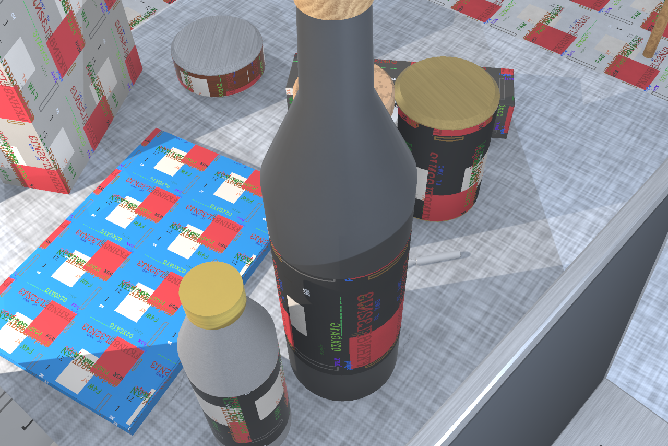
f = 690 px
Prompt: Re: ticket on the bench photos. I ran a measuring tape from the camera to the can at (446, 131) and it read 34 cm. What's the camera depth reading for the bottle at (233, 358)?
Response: 24.8 cm

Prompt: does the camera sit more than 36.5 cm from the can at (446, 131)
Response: no

